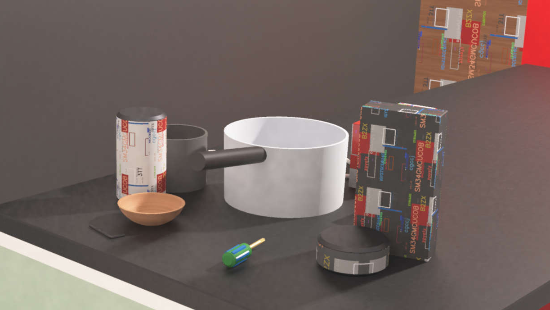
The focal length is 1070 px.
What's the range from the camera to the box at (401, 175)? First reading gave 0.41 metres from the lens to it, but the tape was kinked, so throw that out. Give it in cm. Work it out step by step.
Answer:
True size ~ 10.0 cm
Edges: (357, 177), (440, 184)
Apparent size = sqrt((440 - 357)**2 + (184 - 177)**2) = 83 px
Distance from the camera = focal length * true size / apparent size = 1070 * 10.0 / 83 = 128.9 cm
